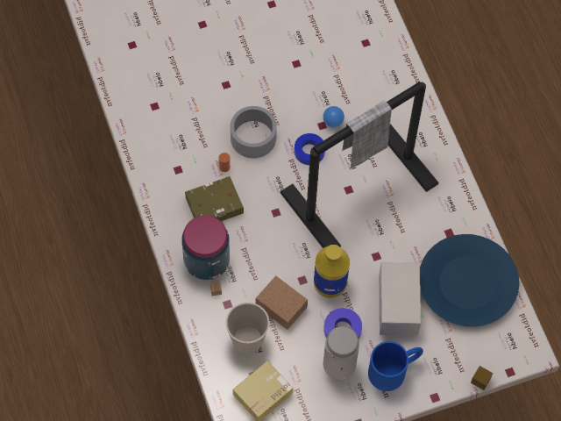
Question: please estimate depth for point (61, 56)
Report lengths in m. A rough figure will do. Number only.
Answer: 4.3

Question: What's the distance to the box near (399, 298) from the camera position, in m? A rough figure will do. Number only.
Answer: 3

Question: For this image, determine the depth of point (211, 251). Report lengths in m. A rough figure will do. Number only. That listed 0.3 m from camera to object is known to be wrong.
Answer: 3

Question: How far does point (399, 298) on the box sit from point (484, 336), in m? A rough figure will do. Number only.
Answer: 0.2

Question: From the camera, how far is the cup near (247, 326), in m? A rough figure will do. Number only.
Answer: 3.1

